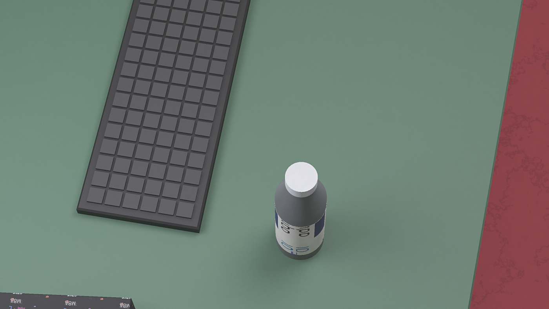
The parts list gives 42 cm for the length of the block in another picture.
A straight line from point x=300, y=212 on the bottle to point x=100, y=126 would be 28 cm long.
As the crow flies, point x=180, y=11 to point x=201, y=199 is 23 cm.
